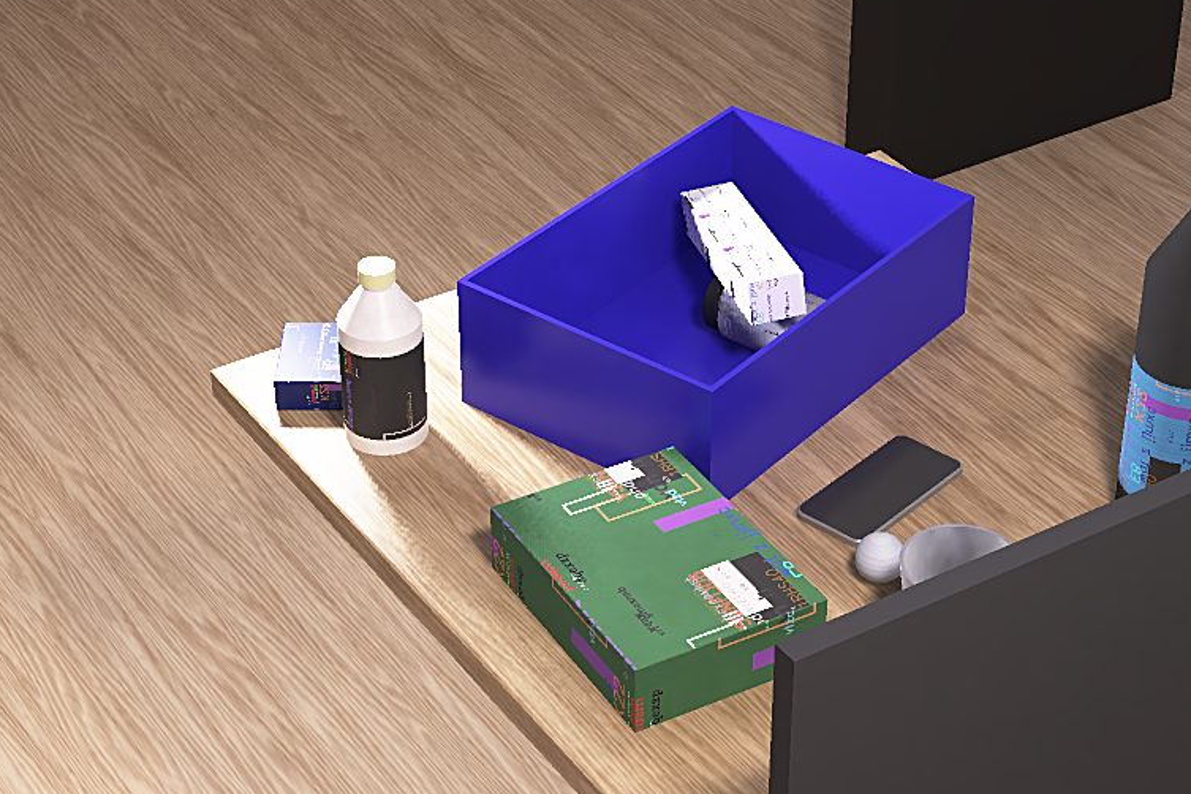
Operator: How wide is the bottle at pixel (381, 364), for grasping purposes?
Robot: Somewhere near 0.07 metres.
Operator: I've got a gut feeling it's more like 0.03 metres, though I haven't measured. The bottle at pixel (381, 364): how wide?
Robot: Roughly 0.07 metres.
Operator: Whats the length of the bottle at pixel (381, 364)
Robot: I'd put the bottle at pixel (381, 364) at 0.17 metres.
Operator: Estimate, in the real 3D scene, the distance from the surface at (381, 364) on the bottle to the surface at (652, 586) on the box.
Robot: They're about 0.33 metres apart.
